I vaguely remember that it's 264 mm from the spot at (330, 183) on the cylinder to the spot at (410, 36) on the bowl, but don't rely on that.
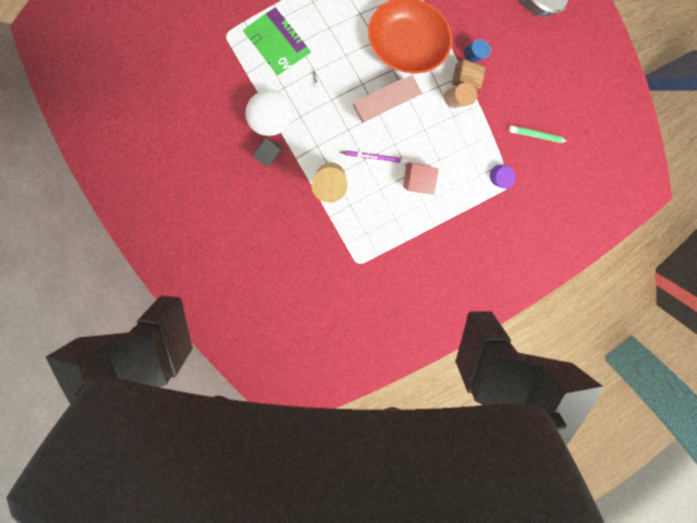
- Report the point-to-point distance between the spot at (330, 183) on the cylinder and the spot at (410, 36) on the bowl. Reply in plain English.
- The straight-line distance between the spot at (330, 183) on the cylinder and the spot at (410, 36) on the bowl is 229 mm.
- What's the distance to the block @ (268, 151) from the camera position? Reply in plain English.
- The block @ (268, 151) sits 372 mm from the camera.
